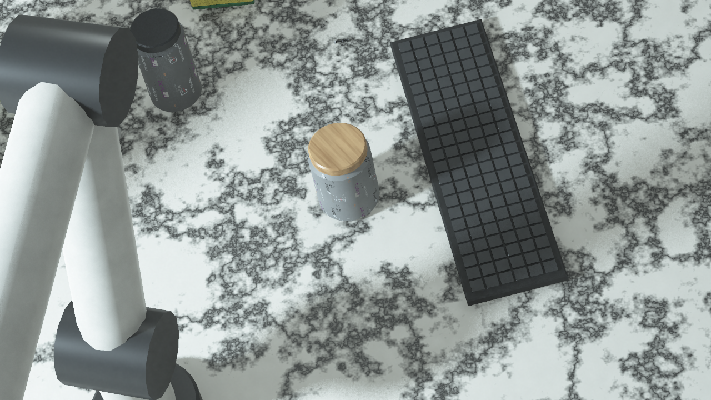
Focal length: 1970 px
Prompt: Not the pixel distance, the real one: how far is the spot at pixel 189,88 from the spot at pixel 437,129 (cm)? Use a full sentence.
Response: A string stretched from the spot at pixel 189,88 to the spot at pixel 437,129 would measure 35 cm.

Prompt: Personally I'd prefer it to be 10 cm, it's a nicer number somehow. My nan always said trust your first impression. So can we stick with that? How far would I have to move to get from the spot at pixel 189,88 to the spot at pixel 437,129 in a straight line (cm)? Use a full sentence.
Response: As the crow flies, the spot at pixel 189,88 to the spot at pixel 437,129 is 35 cm.

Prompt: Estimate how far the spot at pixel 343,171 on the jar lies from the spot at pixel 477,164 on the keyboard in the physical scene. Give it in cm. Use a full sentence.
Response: Between the spot at pixel 477,164 on the keyboard and the spot at pixel 343,171 on the jar, the distance is 20 cm.

